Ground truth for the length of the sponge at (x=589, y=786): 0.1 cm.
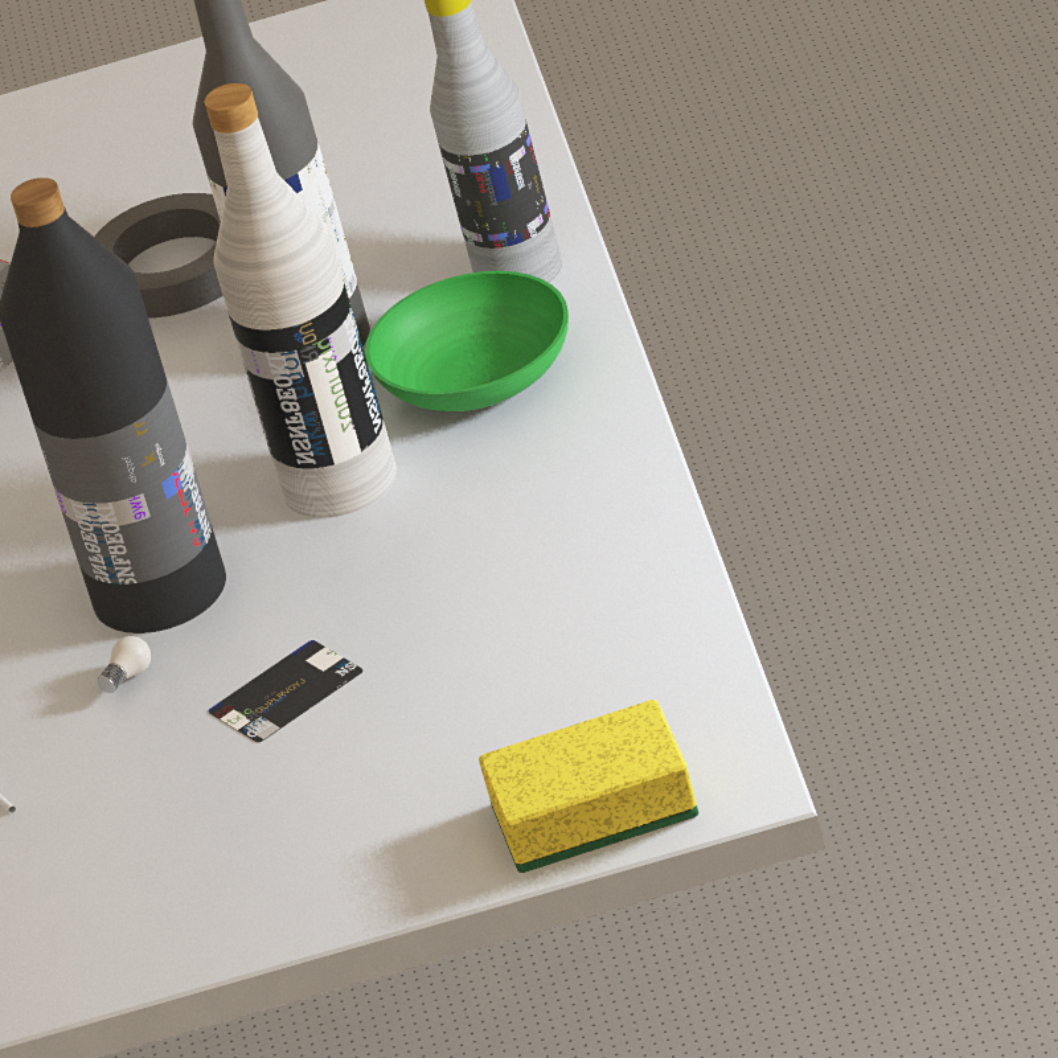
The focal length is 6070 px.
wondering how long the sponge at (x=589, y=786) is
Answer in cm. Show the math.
0.1 cm can't be right, so I'll go by the picture.
Distance from the camera ≈ 354.9 cm
Edges: (496, 815), (681, 755)
Size in the image = √((681 − 496)² + (815 − 755)²) = 194 px
True size = distance from the camera × size in the image / focal length = 354.9 × 194 / 6070 = 11.3 cm
